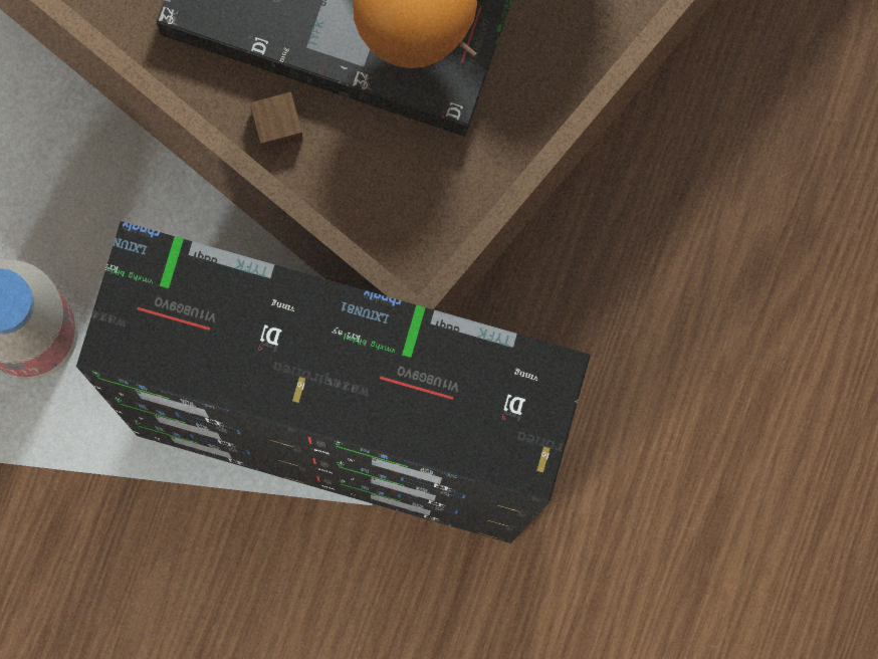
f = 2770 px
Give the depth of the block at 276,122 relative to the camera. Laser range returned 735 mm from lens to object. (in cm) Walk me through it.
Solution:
Distance from the camera = 73.5 cm (your figure)
Answer: 73.5 cm
